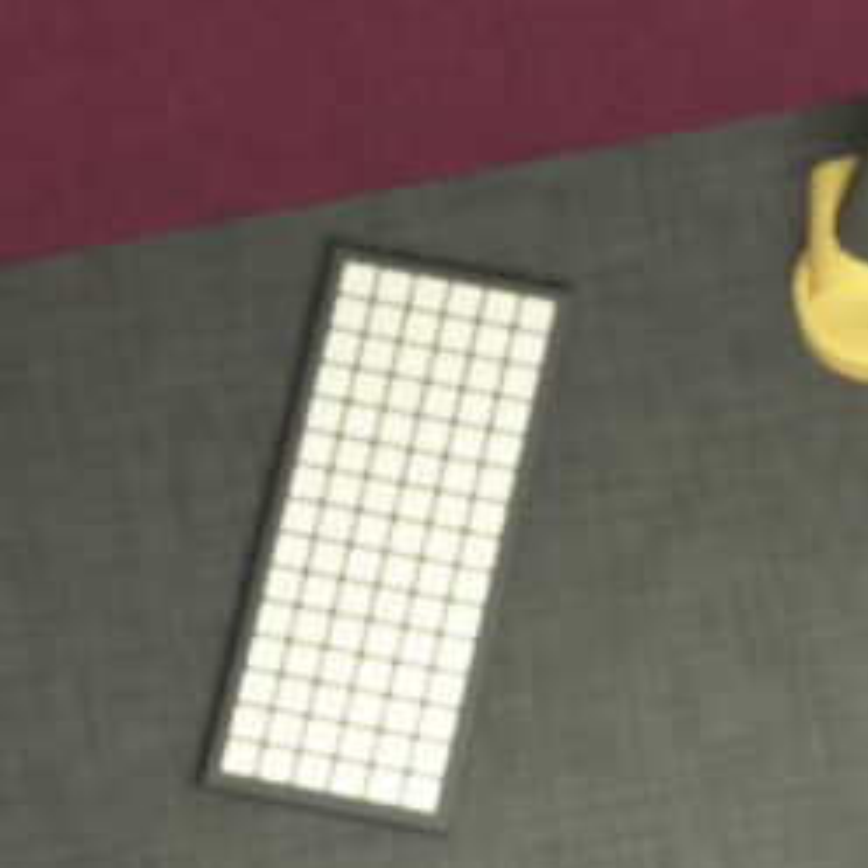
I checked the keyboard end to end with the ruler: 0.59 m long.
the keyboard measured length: 0.59 m
